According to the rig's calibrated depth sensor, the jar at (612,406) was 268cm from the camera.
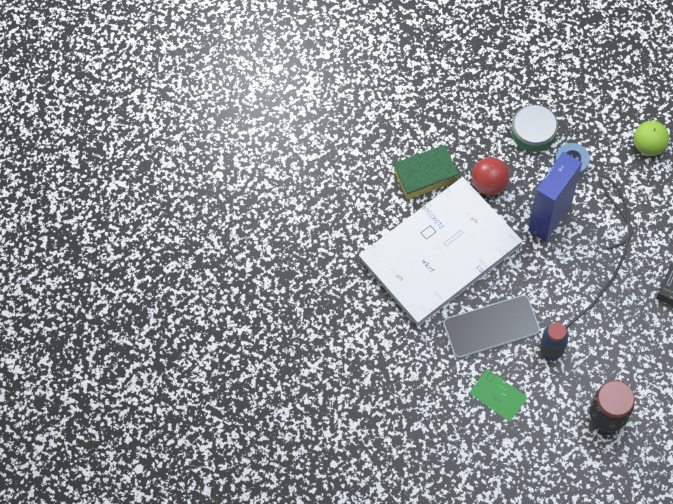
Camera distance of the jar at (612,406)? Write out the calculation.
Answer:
Depth: about 268.0 cm (as stated)
No estimate is needed, so the answer is 268.0 cm.
